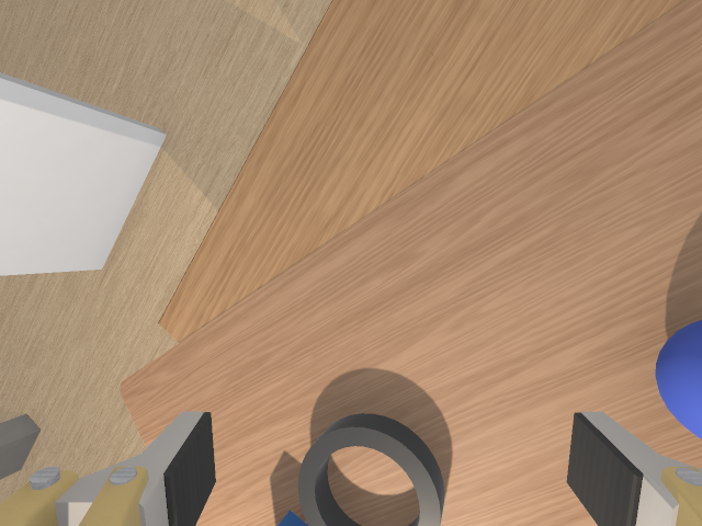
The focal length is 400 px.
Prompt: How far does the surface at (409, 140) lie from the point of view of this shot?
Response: Roughly 28.2 centimetres.

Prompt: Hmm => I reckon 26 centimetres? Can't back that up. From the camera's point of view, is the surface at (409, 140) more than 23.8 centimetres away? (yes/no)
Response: yes

